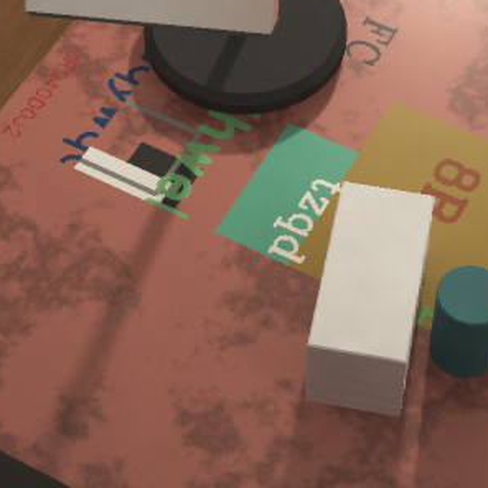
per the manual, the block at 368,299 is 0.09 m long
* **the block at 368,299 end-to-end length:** 0.09 m
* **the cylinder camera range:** 0.69 m
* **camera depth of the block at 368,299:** 0.7 m
